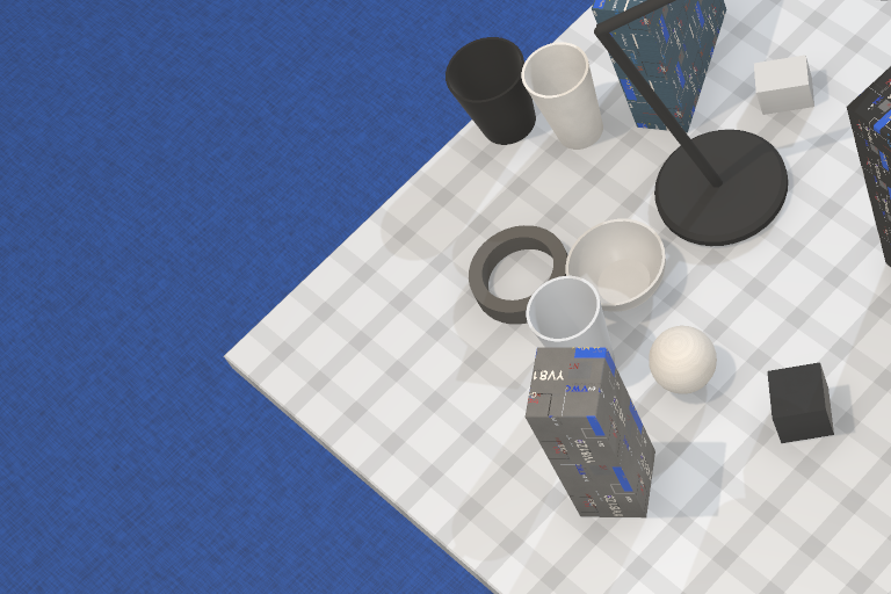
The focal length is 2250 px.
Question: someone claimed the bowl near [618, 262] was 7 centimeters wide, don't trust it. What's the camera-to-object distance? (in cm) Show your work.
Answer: Physical span ≈ 9.3 cm
Opposite edges: (587, 230), (652, 293)
Span in the image = √((652 − 587)² + (293 − 230)²) = 91 px
Depth = focal length × physical span / span in the image = 2250 × 9.3 / 91 = 229.9 cm
